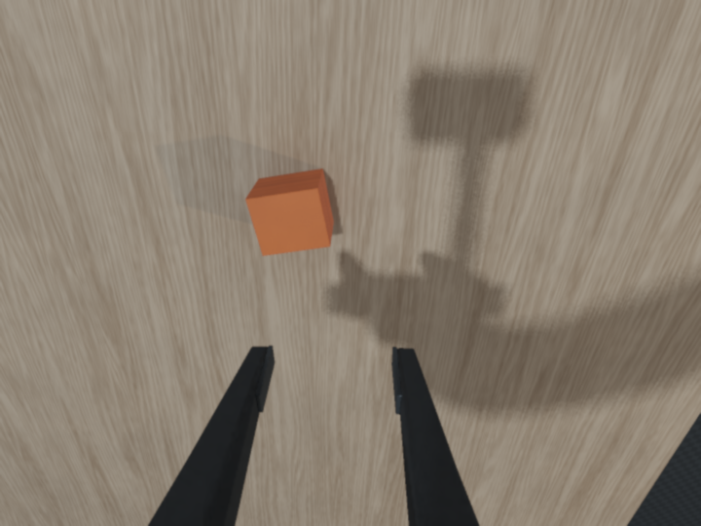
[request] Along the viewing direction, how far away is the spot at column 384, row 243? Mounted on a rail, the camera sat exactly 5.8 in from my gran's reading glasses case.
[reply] ~11.6 in
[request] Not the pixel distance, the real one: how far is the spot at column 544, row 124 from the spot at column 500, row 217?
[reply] ~2.5 in
